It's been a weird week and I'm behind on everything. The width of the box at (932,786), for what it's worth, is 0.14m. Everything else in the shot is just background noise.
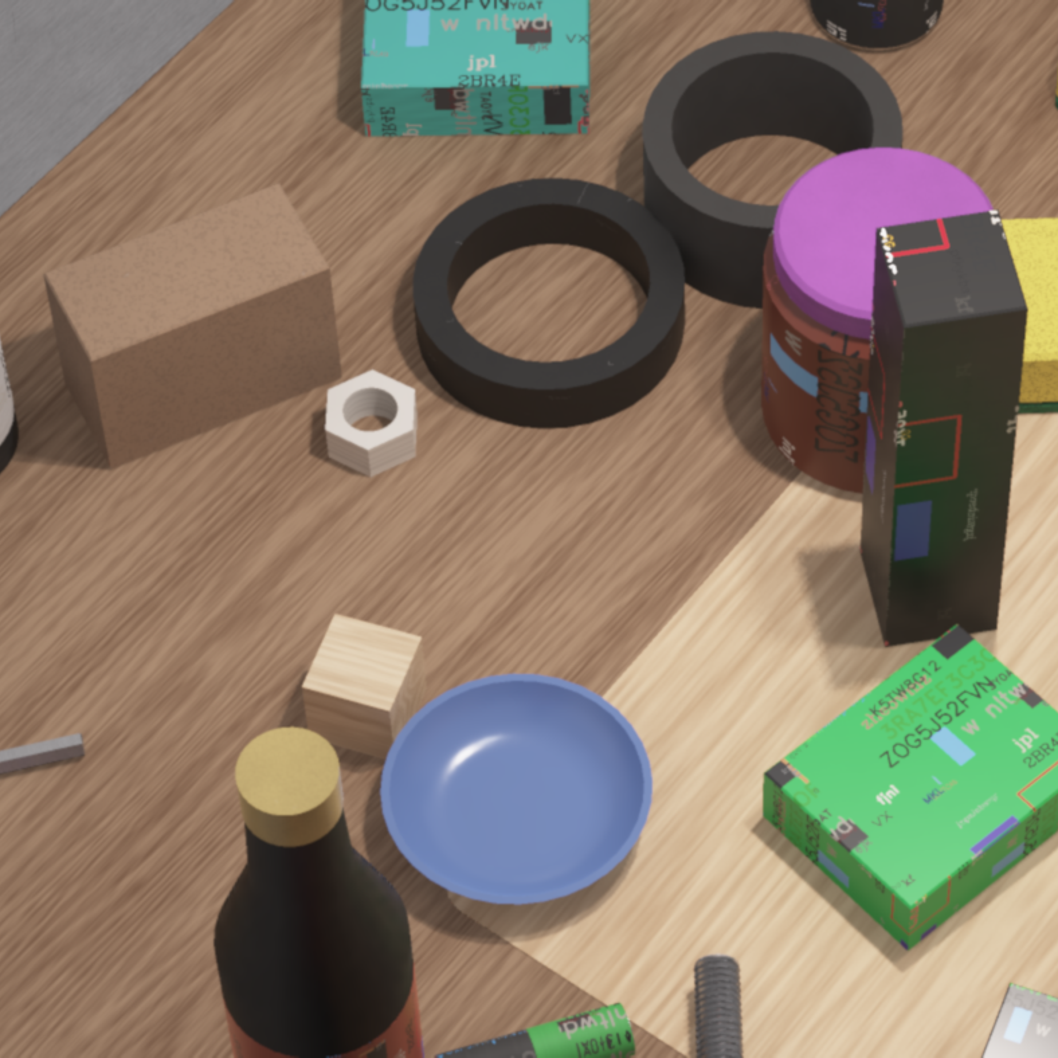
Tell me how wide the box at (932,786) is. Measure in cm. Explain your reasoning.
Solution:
Physical span = 14.0 cm (as stated)
There's nothing to calculate: the width is 14.0 cm.
